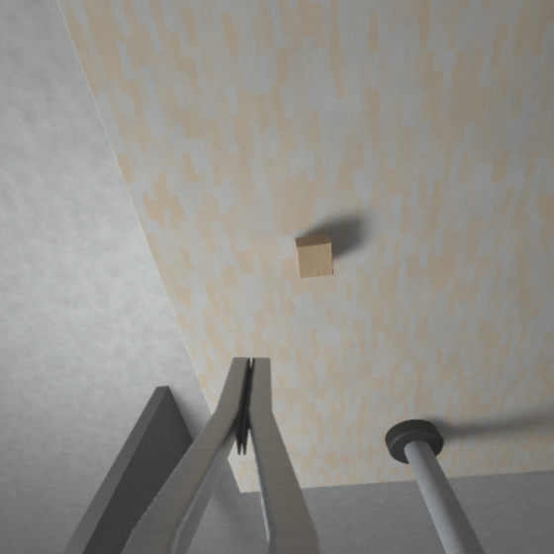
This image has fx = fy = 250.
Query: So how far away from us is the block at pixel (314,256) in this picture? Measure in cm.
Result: 26.6 centimetres
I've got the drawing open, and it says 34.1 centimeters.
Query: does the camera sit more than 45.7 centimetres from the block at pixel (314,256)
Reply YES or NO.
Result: NO
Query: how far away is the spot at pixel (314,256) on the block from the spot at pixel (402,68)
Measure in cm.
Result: 24.3 centimetres
